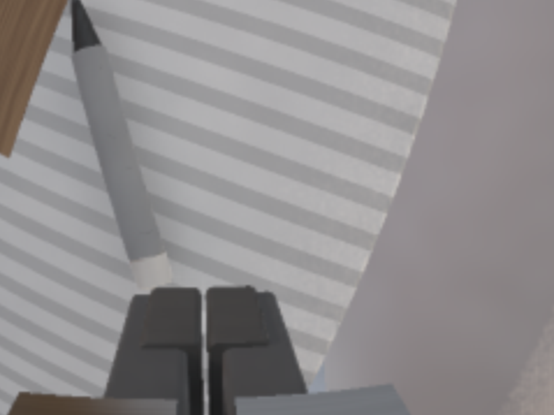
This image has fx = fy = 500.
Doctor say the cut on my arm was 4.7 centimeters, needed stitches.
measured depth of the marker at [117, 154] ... 19.7 centimeters
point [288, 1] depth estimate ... 19.9 centimeters
